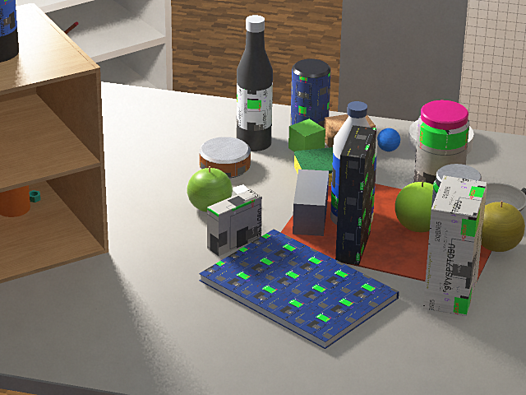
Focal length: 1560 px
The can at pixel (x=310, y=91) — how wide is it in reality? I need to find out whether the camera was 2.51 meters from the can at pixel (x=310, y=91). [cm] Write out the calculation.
Depth ≈ 263.8 cm
Opposite edges: (291, 91), (329, 93)
Size in pixels = √((329 - 291)² + (93 - 91)²) = 38 px
Real size = depth · size in pixels / focal length = 263.8 · 38 / 1560 = 6.4 cm
